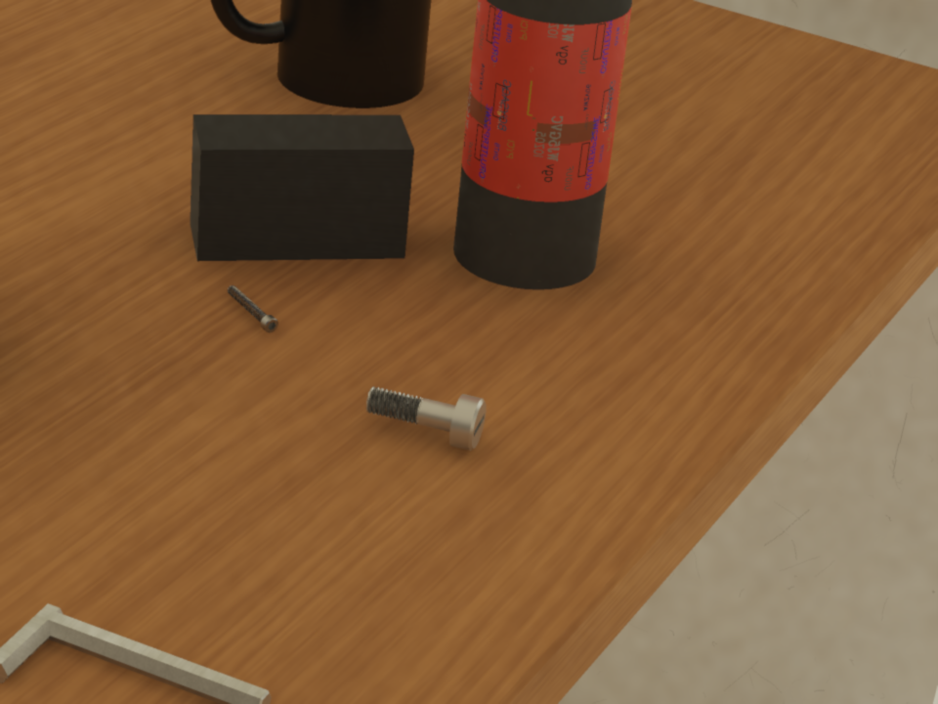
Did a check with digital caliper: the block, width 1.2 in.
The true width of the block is 1.2 in.
